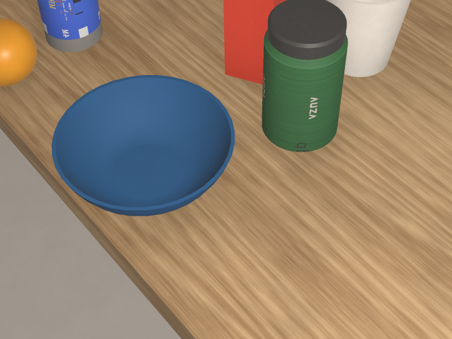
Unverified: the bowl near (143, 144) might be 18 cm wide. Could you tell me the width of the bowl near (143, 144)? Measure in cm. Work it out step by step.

Depth ≈ 62.4 cm
Edge pixels: (52, 145), (234, 145)
Size in the image = 234 − 52 = 182 px
Focal length ≈ 820 px
Physical size = depth × size in the image / focal length = 62.4 × 182 / 820 = 13.8 cm
